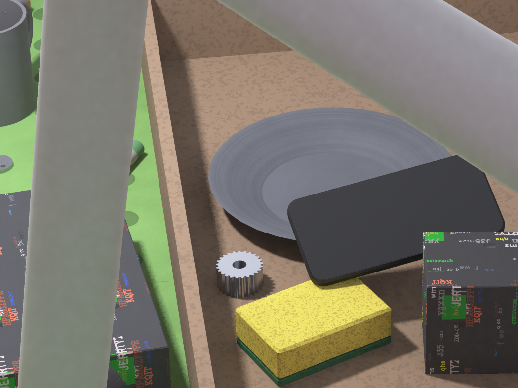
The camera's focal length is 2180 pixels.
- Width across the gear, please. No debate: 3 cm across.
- 3 cm.
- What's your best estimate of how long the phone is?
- 13 cm.
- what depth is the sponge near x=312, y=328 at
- 134 cm.
